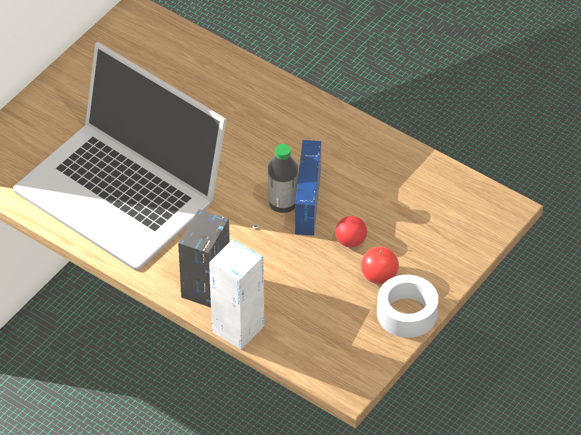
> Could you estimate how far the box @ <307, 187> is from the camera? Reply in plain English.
The range from the camera to the box @ <307, 187> is 4.77 metres.
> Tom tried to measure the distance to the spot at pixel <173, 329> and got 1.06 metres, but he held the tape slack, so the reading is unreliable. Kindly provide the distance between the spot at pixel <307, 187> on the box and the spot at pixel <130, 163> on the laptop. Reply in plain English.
In the real scene, the spot at pixel <307, 187> on the box and the spot at pixel <130, 163> on the laptop are separated by 0.39 metres, point to point.
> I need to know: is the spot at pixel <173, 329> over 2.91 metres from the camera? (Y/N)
Y
